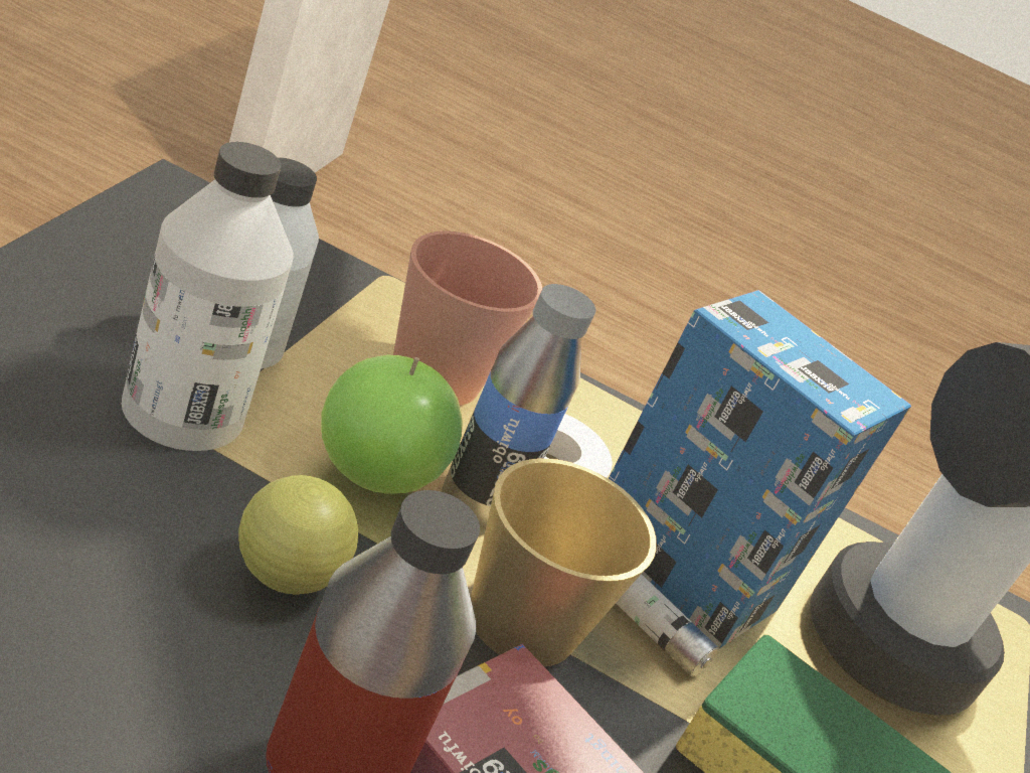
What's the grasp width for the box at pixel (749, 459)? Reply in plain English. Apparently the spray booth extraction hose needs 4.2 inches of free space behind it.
4.7 inches or so.
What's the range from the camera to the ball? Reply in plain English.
That's 23.8 inches.
